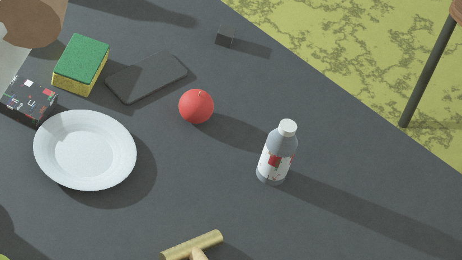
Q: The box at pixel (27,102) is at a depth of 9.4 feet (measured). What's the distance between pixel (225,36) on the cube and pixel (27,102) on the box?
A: 1.9 feet
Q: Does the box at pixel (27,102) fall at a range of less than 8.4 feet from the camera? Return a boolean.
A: false
